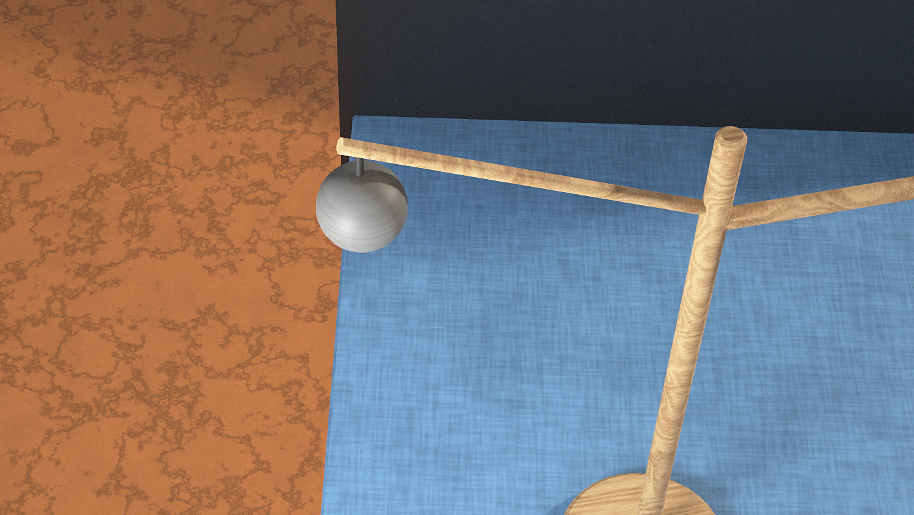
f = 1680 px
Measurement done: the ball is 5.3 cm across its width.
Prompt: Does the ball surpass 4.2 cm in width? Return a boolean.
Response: True

